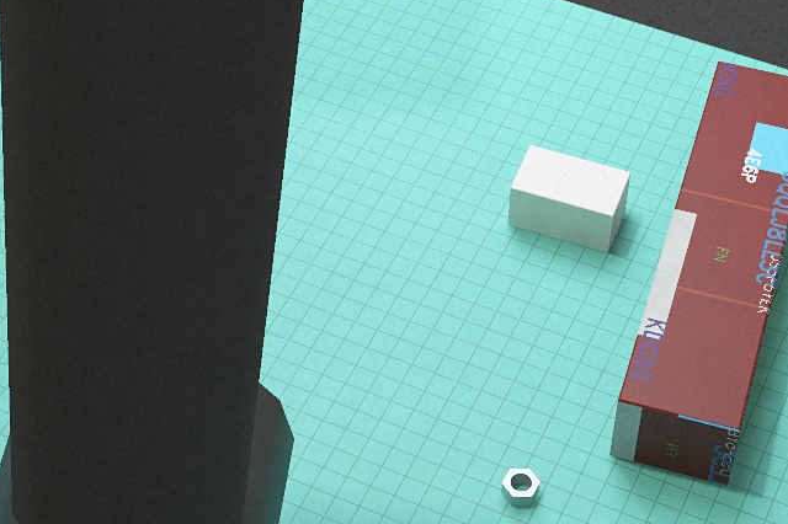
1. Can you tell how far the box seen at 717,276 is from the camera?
Approx. 833 mm.
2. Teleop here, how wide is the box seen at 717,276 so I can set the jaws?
Approx. 47 mm.
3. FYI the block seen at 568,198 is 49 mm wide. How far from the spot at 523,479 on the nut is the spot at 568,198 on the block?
Approx. 134 mm.
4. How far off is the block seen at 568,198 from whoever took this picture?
Approx. 883 mm.
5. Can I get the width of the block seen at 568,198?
49 mm.
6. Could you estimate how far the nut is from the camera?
Approx. 806 mm.
